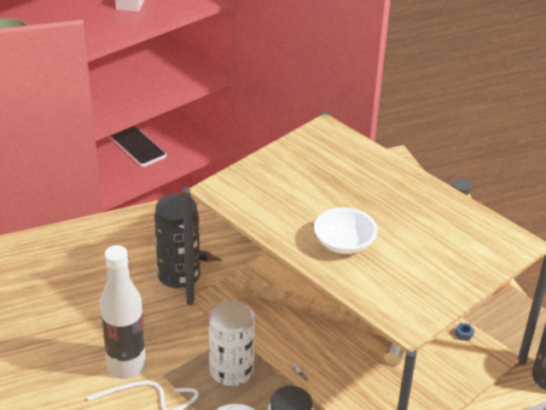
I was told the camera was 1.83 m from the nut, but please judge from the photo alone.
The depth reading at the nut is 1.63 m.
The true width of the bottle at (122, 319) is 0.06 m.
